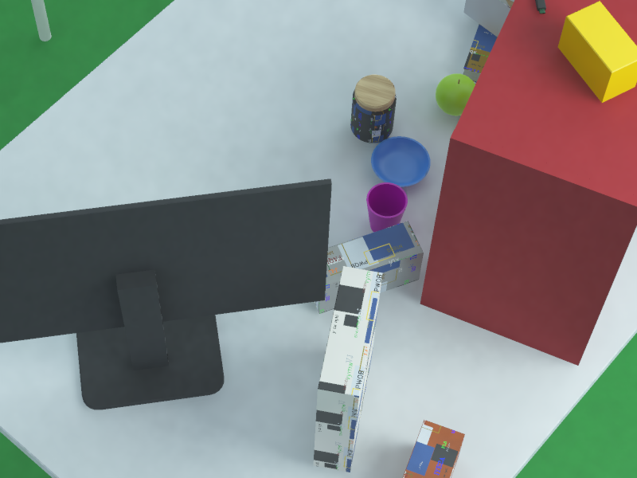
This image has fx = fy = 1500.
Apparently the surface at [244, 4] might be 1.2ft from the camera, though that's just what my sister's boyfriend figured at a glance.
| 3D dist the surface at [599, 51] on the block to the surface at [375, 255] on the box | 1.8ft. |
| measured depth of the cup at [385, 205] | 8.1ft. |
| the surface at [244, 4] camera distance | 8.8ft. |
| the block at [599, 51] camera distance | 6.5ft. |
